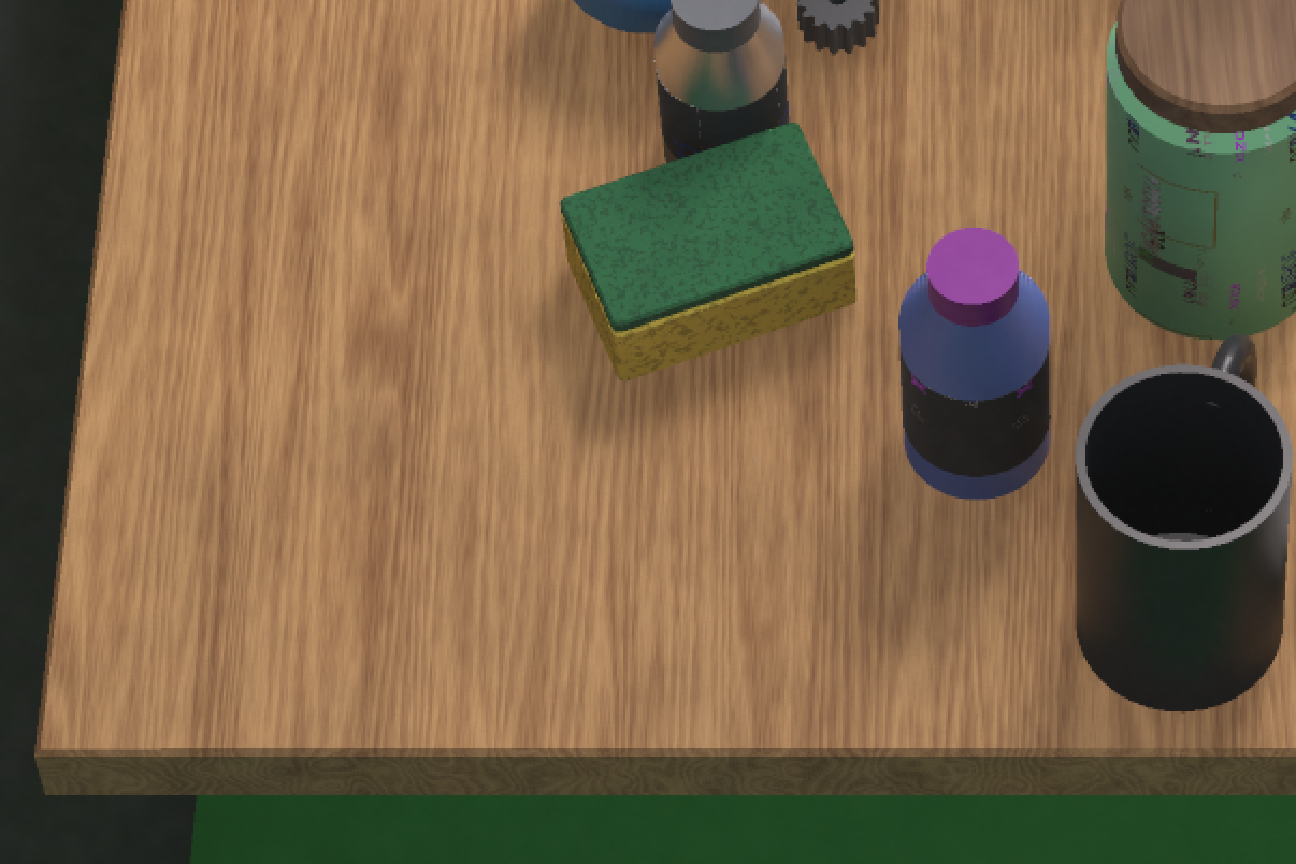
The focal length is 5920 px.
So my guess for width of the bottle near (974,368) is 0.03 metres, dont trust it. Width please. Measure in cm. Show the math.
Distance ≈ 194.0 cm
Endpoints: (901, 364), (1049, 364)
Apparent size = 1049 − 901 = 148 px
Physical size = distance × apparent size / focal length = 194.0 × 148 / 5920 = 4.8 cm
